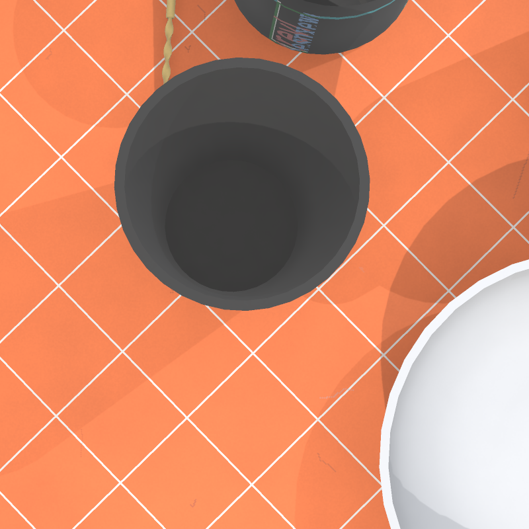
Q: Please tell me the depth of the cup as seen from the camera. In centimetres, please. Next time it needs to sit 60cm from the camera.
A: 63.5
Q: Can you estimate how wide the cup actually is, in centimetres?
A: 7.5
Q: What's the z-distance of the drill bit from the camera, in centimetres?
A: 64.2
